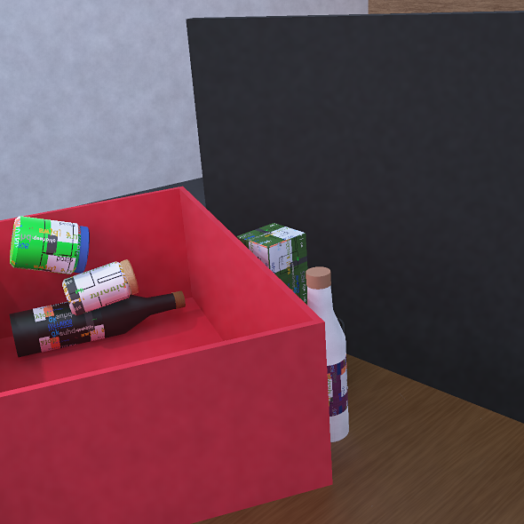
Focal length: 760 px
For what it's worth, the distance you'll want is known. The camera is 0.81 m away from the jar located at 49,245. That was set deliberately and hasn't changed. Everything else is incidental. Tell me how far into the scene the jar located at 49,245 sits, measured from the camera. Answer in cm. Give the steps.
Depth ≈ 81.0 cm (given)
There's nothing to calculate: the depth is 81.0 cm.
